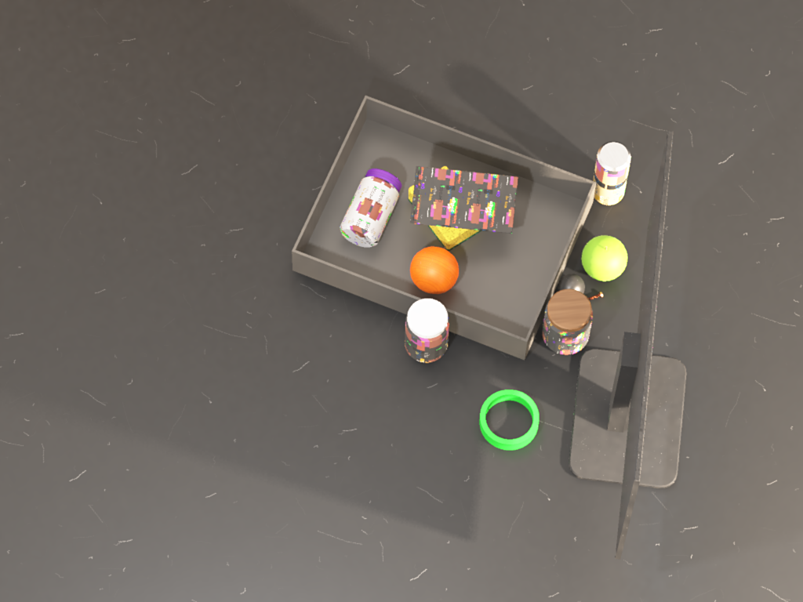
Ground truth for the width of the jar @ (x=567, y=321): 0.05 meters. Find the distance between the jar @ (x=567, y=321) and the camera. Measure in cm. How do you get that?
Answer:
Physical size: about 5.0 cm (your figure)
Edges: (544, 318), (590, 325)
Apparent size = sqrt((590 - 544)^2 + (325 - 318)^2) = 47 px
Focal length: about 3100 px
Distance = focal length * physical size / apparent size = 3100 * 5.0 / 47 = 329.8 cm
